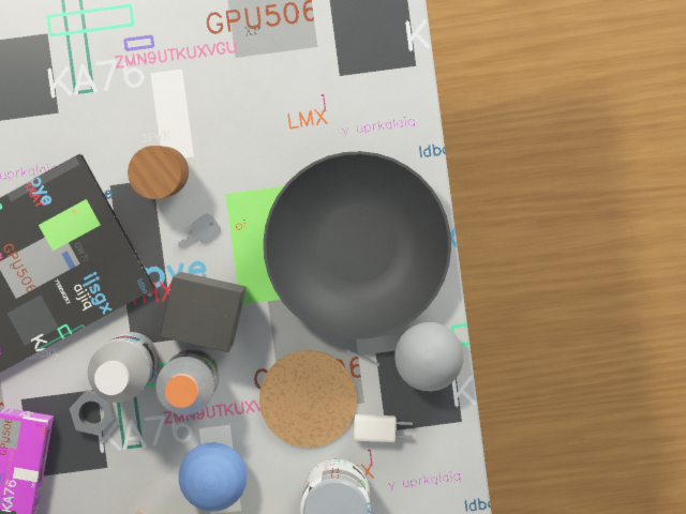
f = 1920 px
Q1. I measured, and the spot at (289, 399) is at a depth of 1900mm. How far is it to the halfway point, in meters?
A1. That comes to 0.95 metres.

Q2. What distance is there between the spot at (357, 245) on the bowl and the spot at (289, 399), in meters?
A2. I get 0.17 metres.

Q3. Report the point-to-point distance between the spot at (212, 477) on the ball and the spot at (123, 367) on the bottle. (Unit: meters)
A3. Straight line: 0.16 metres.

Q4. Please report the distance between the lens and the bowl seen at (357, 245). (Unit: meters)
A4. 1.89 metres from the camera.

